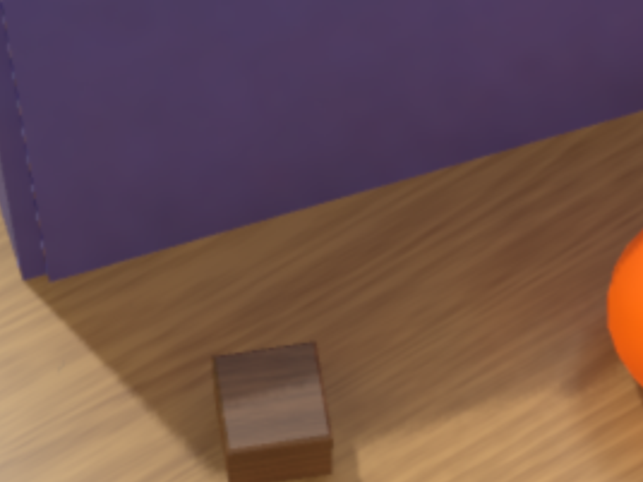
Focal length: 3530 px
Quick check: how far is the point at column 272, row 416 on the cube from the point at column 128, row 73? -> ~13.7 centimeters
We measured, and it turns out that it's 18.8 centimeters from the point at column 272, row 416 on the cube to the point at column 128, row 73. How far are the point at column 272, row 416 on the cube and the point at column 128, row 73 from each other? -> 18.8 centimeters
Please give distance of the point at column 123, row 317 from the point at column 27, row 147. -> ~15.4 centimeters
